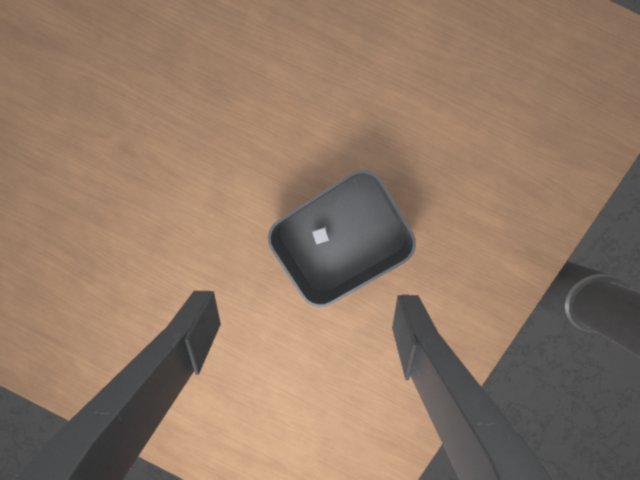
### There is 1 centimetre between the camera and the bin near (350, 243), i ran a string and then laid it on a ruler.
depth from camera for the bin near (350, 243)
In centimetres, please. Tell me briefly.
That 1 centimetre doesn't fit this picture. I'd estimate 46 centimetres.

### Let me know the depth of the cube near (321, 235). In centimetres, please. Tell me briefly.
Its depth is about 44.2 centimetres.

